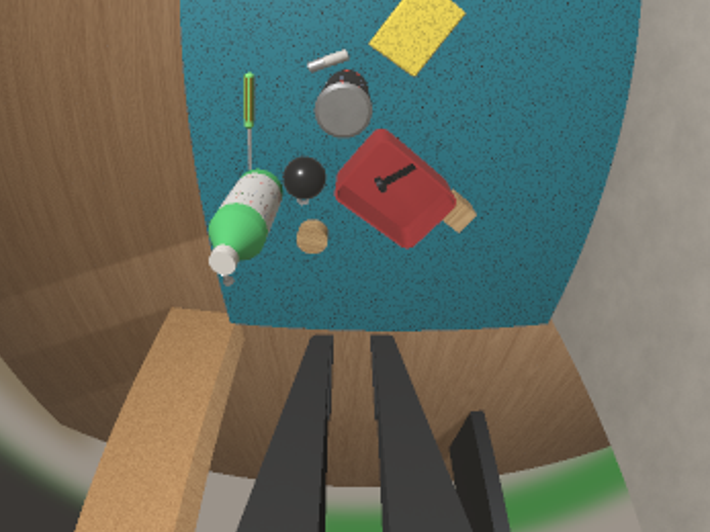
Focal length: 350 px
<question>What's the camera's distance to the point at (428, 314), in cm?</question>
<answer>63.4</answer>
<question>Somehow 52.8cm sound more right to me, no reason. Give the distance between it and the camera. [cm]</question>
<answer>63.4</answer>
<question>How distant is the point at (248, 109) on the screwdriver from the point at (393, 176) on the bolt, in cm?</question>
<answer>21</answer>
